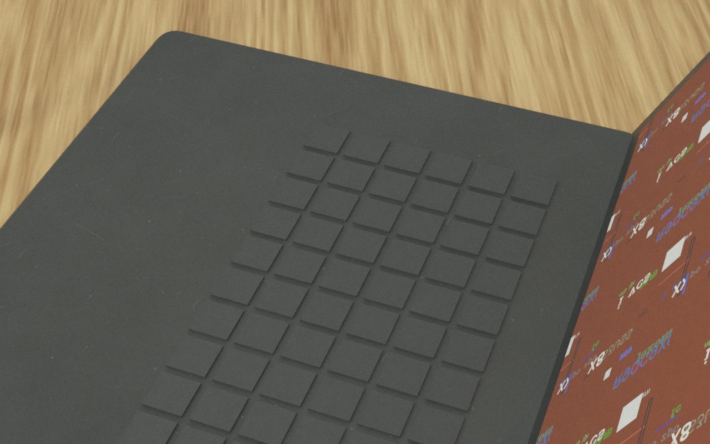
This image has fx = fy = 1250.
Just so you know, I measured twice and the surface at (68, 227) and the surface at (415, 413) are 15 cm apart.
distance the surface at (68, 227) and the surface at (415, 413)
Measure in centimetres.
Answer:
15 cm
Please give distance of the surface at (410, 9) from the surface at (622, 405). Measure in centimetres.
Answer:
28.7 cm
